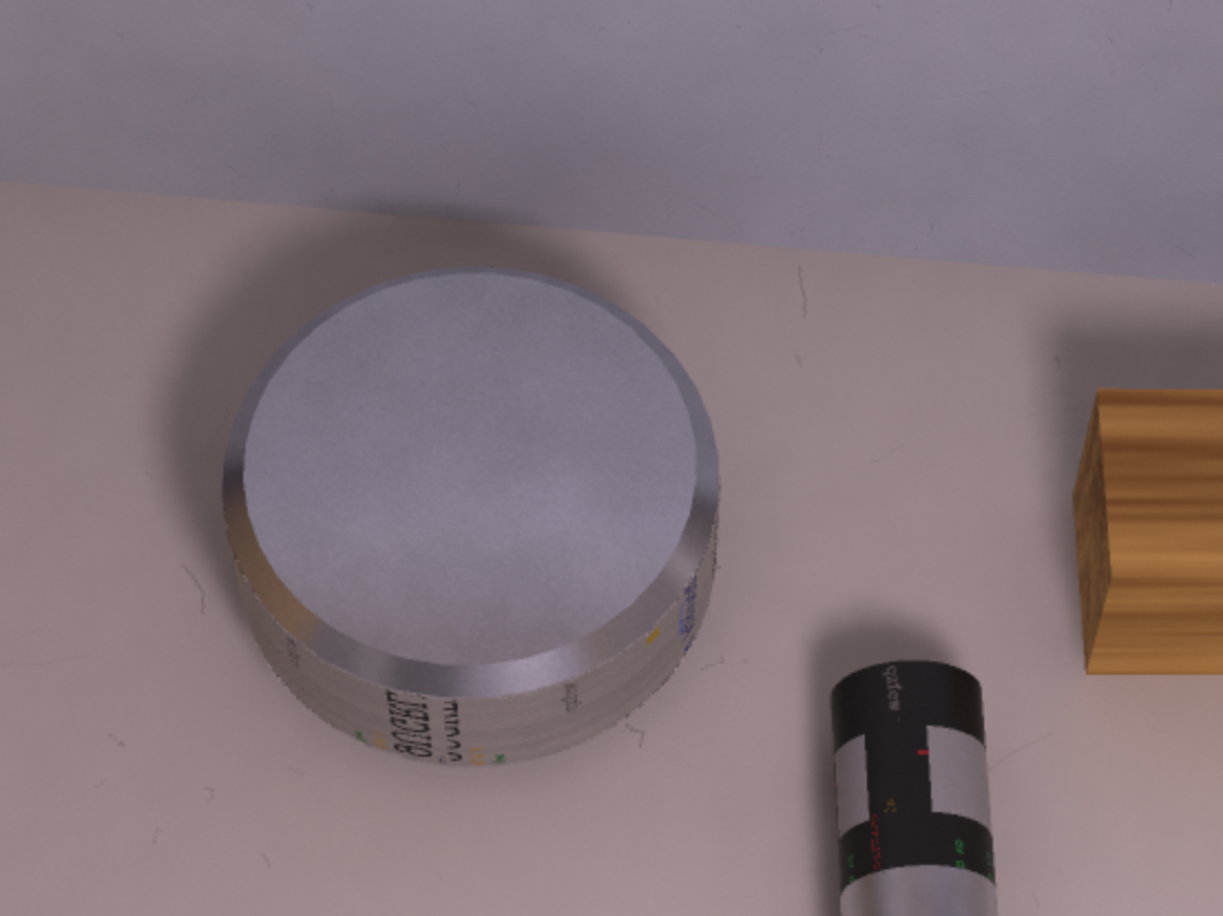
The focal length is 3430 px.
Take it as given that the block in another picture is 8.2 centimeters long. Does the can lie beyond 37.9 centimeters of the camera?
Yes

